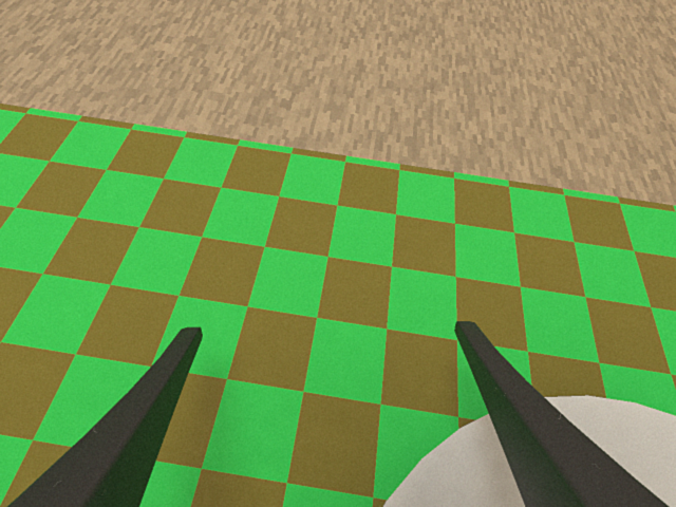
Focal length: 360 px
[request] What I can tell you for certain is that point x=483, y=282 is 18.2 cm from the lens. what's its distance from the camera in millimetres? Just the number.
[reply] 182
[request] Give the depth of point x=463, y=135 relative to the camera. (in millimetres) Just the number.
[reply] 1630
